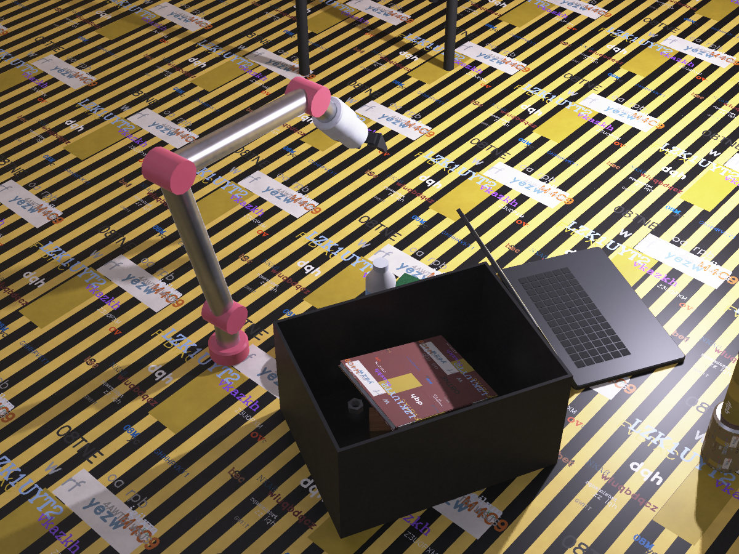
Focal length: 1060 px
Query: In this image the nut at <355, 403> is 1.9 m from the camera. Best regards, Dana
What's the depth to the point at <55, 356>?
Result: 2 m
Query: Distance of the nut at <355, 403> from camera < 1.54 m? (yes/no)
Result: no
